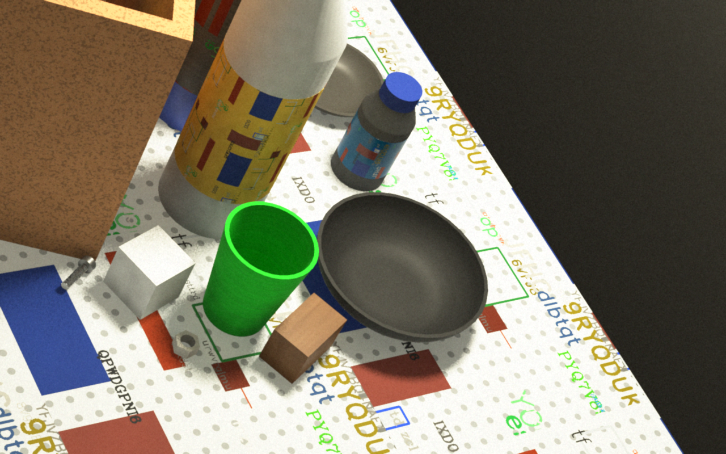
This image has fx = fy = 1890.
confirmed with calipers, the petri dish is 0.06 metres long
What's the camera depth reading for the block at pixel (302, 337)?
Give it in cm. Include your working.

Actual size ≈ 5.9 cm
Edge pixels: (272, 367), (332, 308)
Size in pixels = √((332 - 272)² + (367 - 308)²) = 84 px
Depth = focal length · actual size / size in pixels = 1890 · 5.9 / 84 = 132.8 cm
